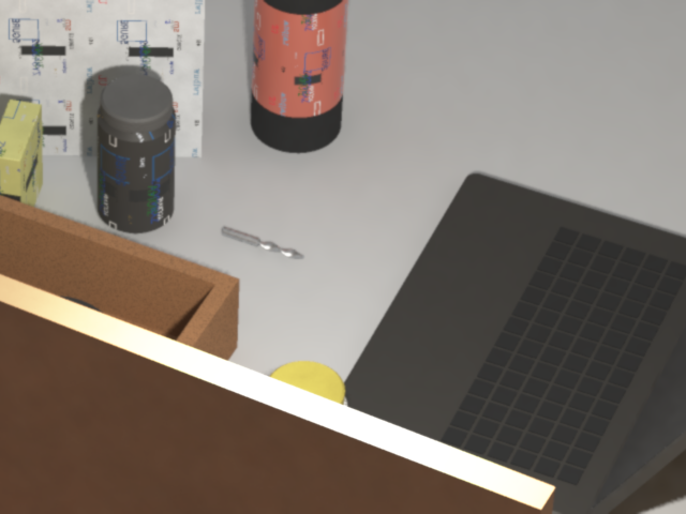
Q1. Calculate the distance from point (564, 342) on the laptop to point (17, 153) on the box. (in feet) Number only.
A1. 1.5

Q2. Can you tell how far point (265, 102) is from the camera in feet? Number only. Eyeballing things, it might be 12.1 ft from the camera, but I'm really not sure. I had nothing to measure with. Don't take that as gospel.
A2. 11.1

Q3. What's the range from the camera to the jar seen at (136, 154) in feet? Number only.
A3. 10.7

